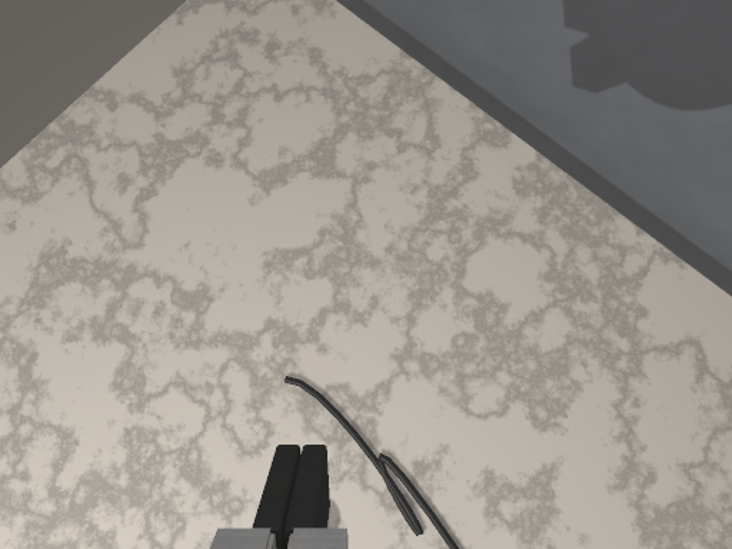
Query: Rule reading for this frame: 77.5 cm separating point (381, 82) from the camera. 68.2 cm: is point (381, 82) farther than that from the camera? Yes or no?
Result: Yes.
